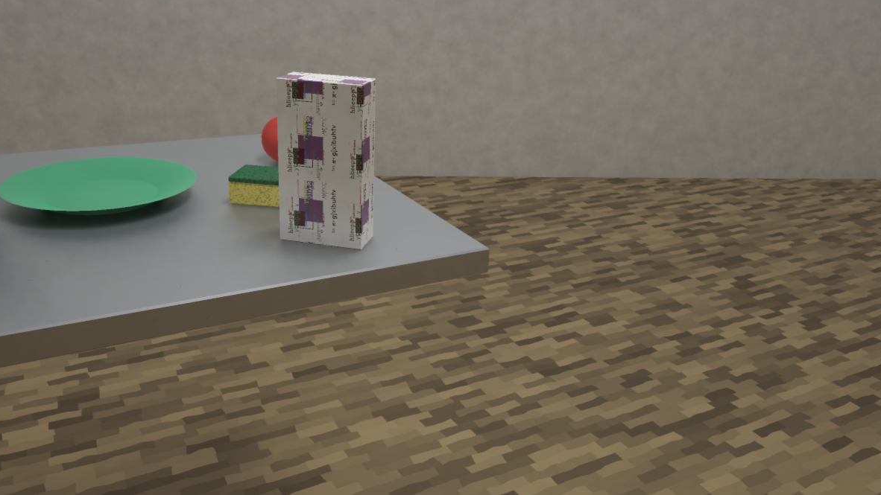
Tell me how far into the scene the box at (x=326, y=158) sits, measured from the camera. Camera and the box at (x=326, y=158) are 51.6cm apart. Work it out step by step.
Depth ≈ 51.6 cm (from the question)
There's nothing to calculate: the depth is 51.6 cm.
